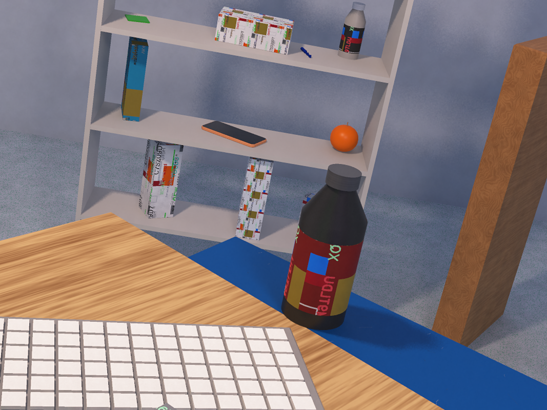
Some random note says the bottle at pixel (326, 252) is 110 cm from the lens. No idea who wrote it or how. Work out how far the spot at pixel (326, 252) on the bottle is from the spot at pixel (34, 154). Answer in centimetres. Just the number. 253.9
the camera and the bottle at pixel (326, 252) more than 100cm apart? No.
